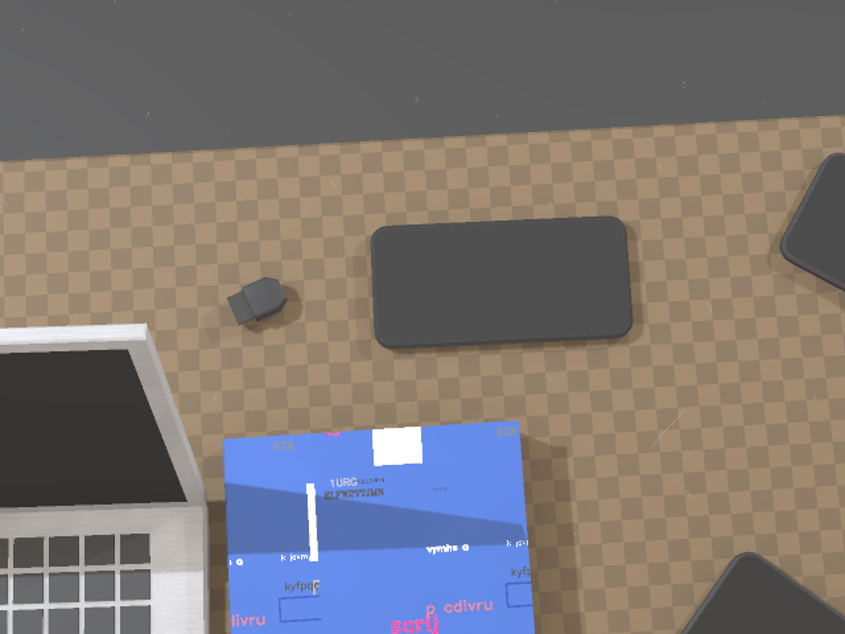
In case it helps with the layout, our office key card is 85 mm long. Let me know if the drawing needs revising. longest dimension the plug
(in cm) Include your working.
Distance ≈ 84.3 cm
Edges: (233, 312), (282, 290)
Span in the image = √((282 - 233)² + (312 - 290)²) = 54 px
Focal length ≈ 1520 px
True span = distance · span in the image / focal length = 84.3 · 54 / 1520 = 3.0 cm
